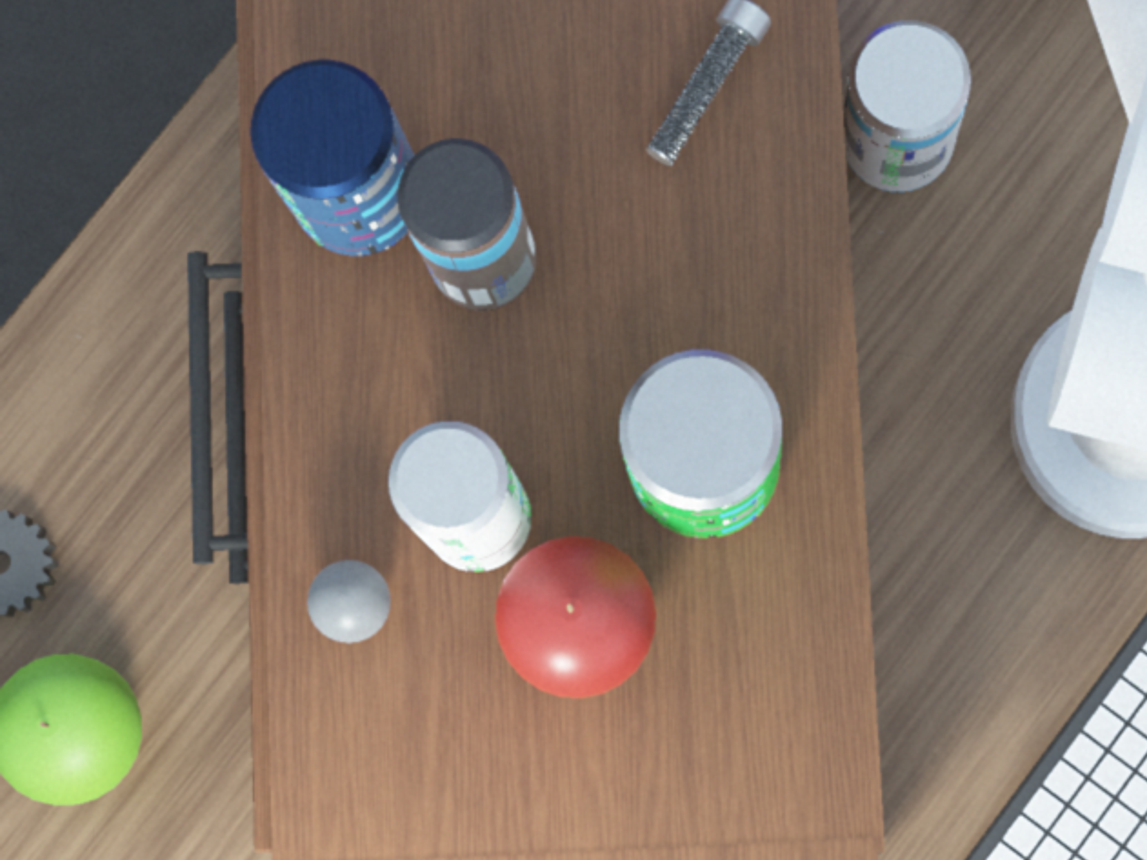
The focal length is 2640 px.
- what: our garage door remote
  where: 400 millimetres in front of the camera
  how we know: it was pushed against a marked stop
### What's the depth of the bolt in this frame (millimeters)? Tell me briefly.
The depth is 1317 millimetres.

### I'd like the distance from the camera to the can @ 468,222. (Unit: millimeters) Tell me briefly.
Around 1188 millimetres.

